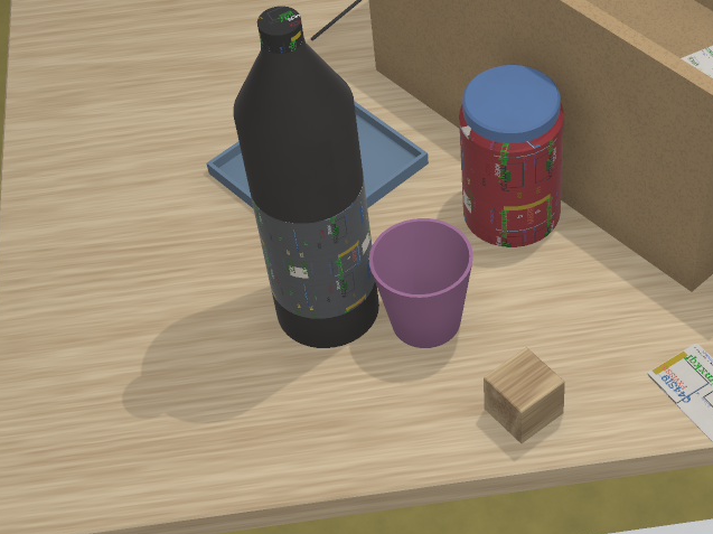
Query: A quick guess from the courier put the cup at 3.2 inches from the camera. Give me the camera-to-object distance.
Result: about 48.3 inches
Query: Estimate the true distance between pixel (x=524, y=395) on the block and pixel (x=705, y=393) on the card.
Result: about 6.2 inches
